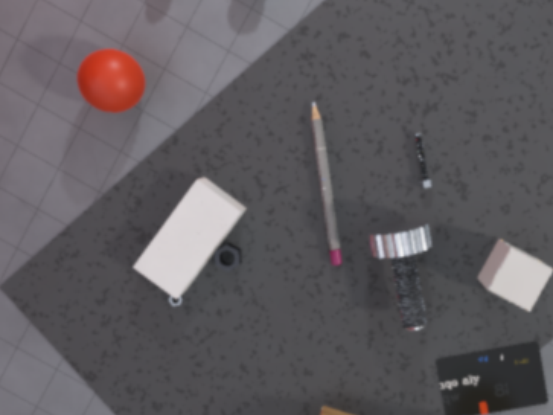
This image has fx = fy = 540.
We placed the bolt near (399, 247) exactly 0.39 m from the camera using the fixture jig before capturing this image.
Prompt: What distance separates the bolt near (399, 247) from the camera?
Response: 0.39 m.

